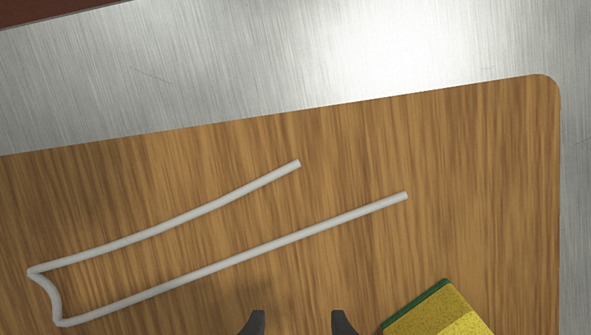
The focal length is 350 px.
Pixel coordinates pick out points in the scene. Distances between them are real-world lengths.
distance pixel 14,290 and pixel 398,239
271 millimeters
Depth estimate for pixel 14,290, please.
246 millimeters
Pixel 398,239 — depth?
240 millimeters
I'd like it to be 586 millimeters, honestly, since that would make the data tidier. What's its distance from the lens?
240 millimeters
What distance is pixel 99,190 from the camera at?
231 millimeters
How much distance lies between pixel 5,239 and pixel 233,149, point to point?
169 millimeters
